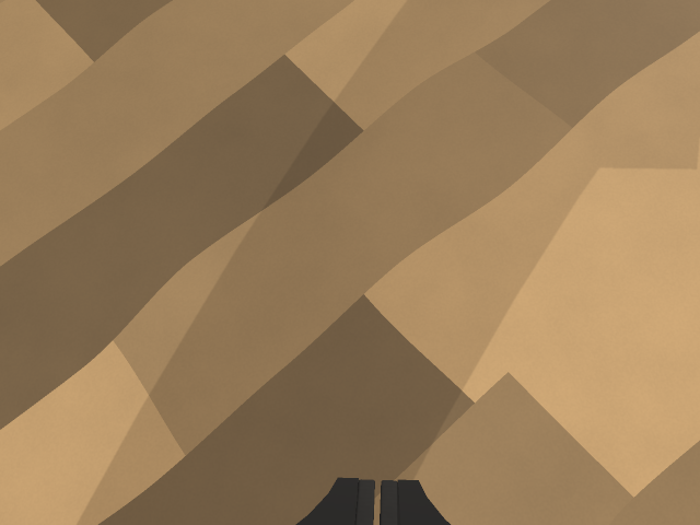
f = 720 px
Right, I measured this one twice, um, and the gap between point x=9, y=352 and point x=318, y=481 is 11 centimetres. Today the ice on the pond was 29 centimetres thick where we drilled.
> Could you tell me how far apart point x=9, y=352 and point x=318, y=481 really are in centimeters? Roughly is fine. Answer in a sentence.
The answer is 11 centimetres.
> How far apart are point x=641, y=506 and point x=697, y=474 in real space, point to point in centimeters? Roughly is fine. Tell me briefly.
Straight line: 2 centimetres.
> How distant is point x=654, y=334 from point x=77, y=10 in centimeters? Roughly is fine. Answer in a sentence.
I get 25 centimetres.
